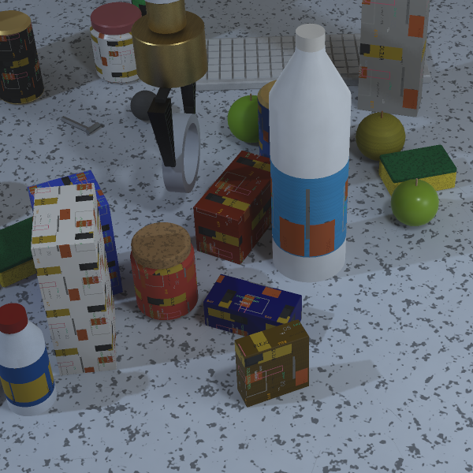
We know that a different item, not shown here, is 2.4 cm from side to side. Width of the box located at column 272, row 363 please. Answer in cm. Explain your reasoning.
Depth: about 106.5 cm
Endpoints: (237, 375), (308, 351)
Apparent span = sqrt((308 - 237)^2 + (375 - 351)^2) = 75 px
Focal length: about 1040 px
True span = depth * apparent span / focal length = 106.5 * 75 / 1040 = 7.7 cm
